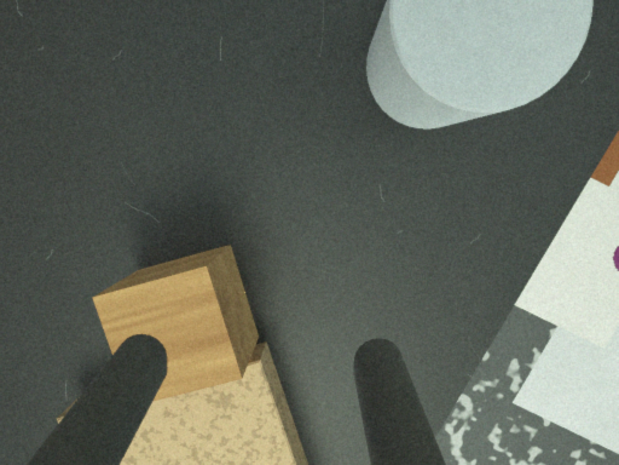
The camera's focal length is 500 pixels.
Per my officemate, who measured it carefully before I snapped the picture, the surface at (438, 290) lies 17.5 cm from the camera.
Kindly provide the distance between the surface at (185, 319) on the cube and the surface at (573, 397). It comes to 14 cm.
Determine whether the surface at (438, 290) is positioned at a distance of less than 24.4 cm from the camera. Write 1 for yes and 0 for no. 1
